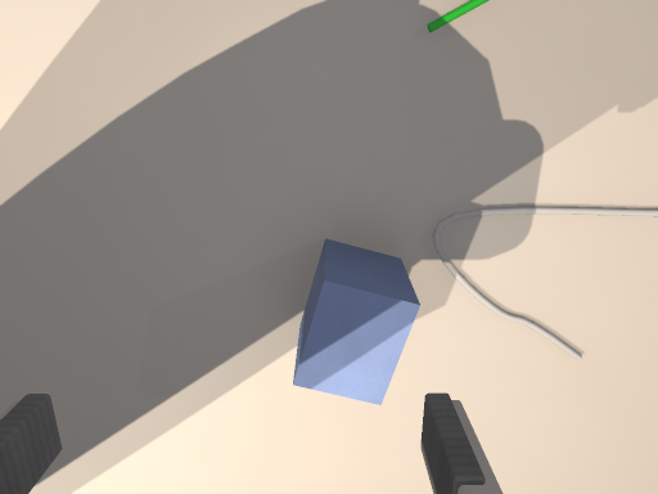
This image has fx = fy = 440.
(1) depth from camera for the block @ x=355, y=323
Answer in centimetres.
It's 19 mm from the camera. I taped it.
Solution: About 18.8 cm, going by the photo. Is 19 mm a typo?
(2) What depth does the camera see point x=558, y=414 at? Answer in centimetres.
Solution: Roughly 27.1 cm.
